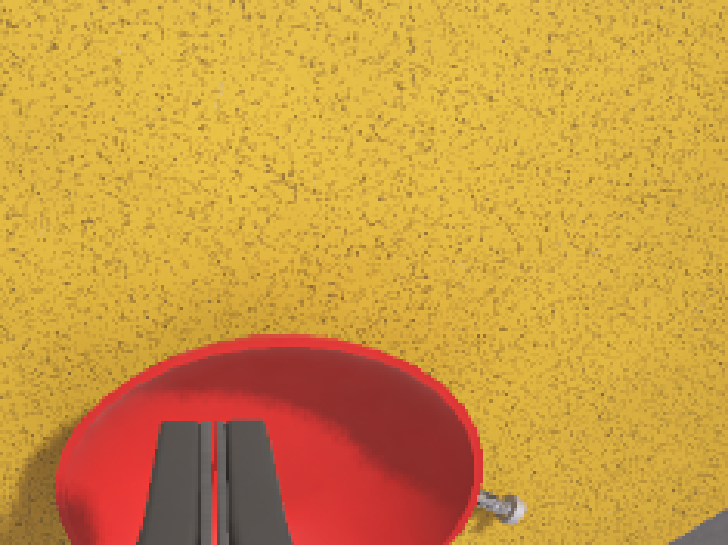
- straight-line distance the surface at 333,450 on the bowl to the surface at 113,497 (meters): 0.075
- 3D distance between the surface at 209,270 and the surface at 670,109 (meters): 0.145
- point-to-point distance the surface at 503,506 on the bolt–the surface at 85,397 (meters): 0.159
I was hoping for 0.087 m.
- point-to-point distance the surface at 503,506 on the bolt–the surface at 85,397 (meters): 0.159
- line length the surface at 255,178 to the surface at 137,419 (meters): 0.086
